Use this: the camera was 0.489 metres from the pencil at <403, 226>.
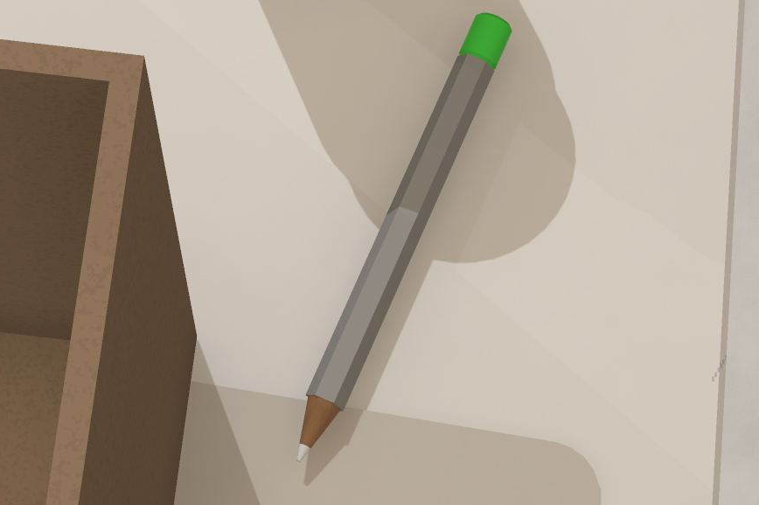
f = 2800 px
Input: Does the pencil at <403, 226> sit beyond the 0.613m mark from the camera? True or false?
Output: False.
